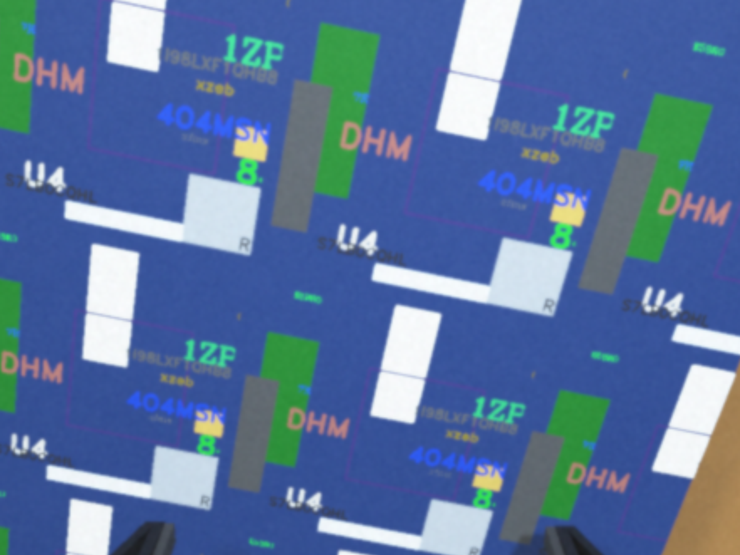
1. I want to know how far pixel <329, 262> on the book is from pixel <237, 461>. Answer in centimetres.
4.3 cm
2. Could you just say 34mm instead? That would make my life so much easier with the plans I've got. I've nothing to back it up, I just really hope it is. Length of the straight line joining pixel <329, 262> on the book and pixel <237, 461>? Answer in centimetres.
4.3 cm
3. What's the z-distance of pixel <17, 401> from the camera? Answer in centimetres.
14.2 cm
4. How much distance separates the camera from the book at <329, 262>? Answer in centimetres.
13.1 cm
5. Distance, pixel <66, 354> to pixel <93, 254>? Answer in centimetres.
2 cm
